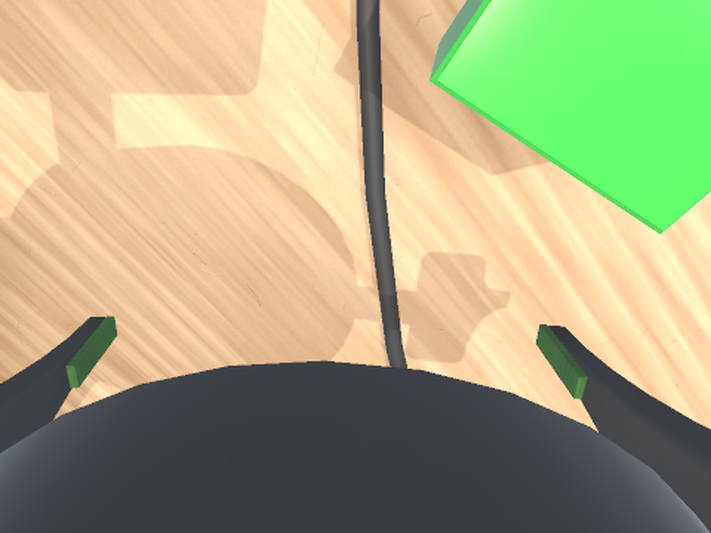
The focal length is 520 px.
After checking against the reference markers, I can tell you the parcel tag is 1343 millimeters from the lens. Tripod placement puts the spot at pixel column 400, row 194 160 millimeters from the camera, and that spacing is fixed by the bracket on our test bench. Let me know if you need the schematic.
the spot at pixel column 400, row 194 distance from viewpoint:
160 millimeters.
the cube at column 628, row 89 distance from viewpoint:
89 millimeters.
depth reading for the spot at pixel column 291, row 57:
145 millimeters.
